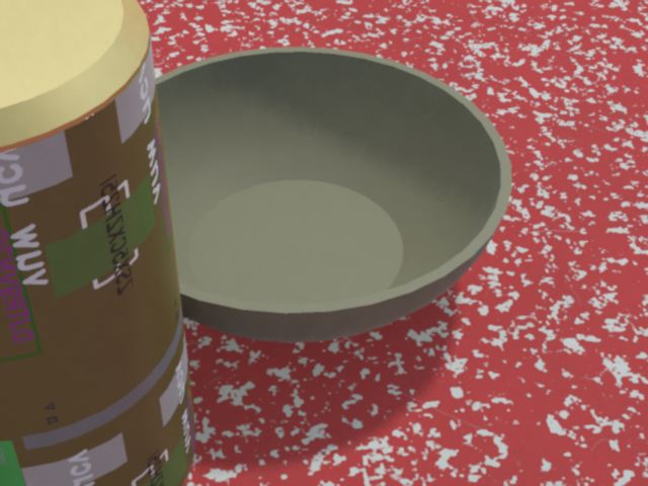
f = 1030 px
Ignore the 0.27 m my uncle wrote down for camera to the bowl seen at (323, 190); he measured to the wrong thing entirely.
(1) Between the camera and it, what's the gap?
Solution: 0.33 m
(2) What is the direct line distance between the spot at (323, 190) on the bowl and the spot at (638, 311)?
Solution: 0.103 m
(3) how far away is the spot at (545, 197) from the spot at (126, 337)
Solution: 0.179 m
